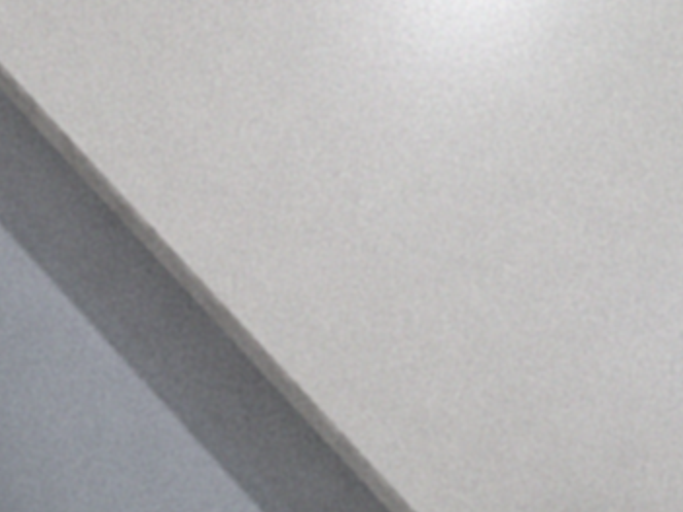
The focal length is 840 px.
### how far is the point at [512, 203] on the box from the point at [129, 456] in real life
About 8.2 centimetres

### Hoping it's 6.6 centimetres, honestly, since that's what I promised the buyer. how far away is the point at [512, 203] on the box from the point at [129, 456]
About 8.2 centimetres

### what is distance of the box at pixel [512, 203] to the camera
About 14.9 centimetres

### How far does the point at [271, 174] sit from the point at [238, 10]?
About 3.1 centimetres

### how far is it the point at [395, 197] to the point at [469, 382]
About 3.4 centimetres

